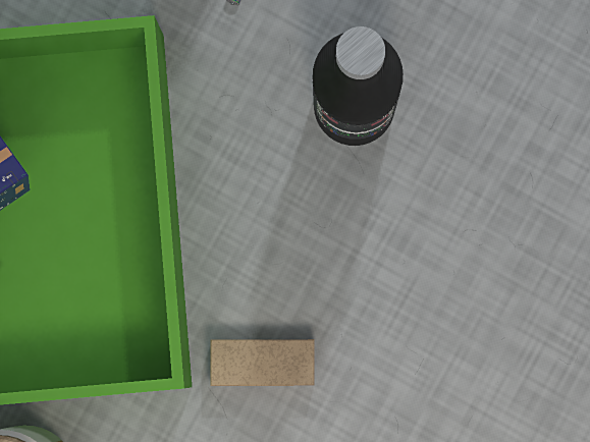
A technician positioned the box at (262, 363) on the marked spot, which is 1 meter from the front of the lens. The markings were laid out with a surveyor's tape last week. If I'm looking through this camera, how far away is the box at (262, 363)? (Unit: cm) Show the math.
Distance = 100.0 cm (given)
There's nothing to calculate: the depth is 100.0 cm.
